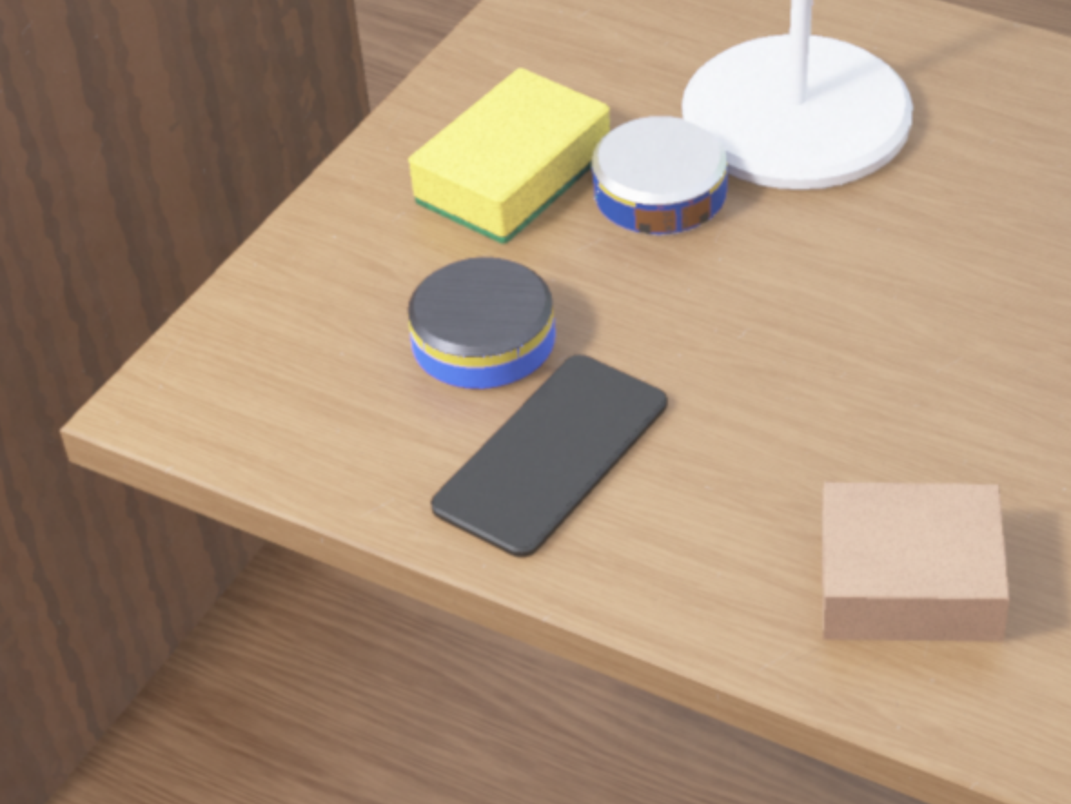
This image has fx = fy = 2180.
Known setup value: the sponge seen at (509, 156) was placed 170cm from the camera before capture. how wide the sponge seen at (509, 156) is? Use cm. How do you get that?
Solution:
Distance from the camera ≈ 170.0 cm (from the question)
Edge pixels: (470, 108), (552, 201)
Apparent span = sqrt((552 - 470)^2 + (201 - 108)^2) = 124 px
Actual span = distance from the camera * apparent span / focal length = 170.0 * 124 / 2180 = 9.7 cm
